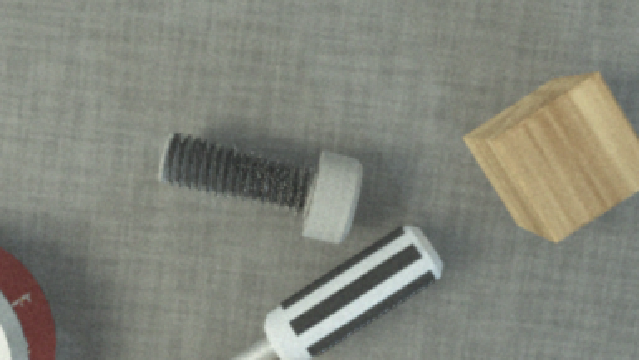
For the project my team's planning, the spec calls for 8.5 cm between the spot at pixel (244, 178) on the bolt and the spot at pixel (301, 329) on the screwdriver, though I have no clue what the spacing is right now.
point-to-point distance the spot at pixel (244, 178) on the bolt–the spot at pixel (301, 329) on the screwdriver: 5.7 cm.
